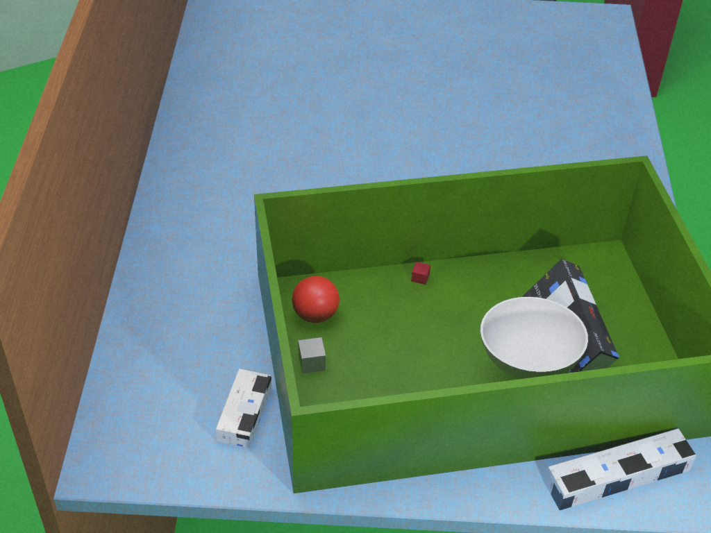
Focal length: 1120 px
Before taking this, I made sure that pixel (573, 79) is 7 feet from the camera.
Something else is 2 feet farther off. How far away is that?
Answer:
9 feet
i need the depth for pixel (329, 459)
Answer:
approx. 4.7 feet
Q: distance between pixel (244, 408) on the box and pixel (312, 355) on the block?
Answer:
approx. 0.4 feet
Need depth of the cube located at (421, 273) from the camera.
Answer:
approx. 5.7 feet
